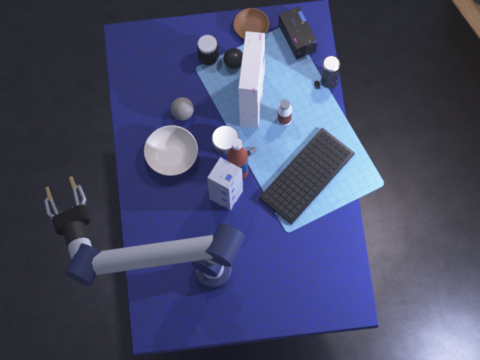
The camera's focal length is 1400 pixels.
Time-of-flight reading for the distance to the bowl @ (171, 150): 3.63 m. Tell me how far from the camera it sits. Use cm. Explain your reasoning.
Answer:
Depth = 363.0 cm, as given
Answer: 363.0 cm
